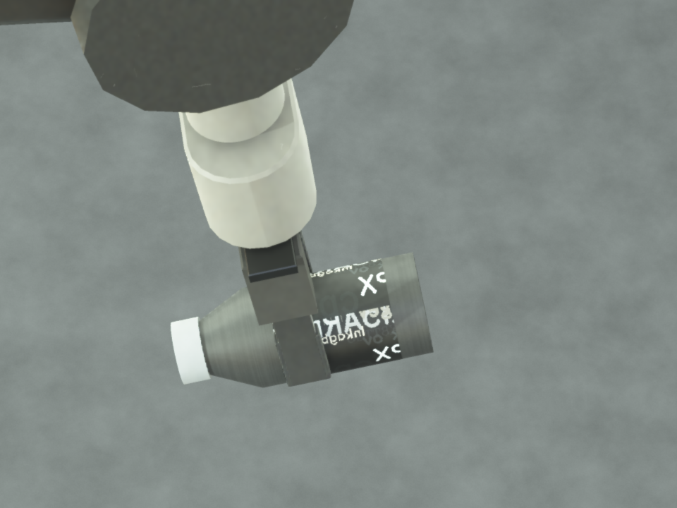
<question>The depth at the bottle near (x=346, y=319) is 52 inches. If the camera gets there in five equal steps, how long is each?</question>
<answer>10.4 inches</answer>
